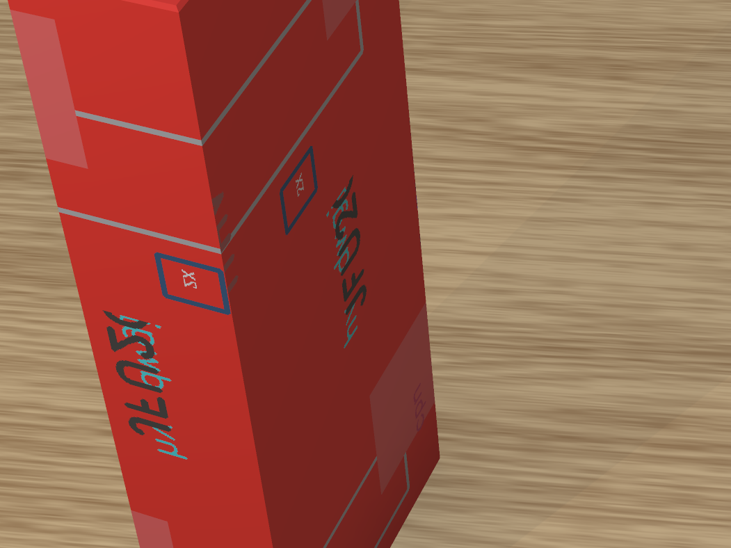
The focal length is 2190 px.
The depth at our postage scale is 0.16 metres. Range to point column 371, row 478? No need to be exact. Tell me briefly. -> Estimated at 0.52 metres.
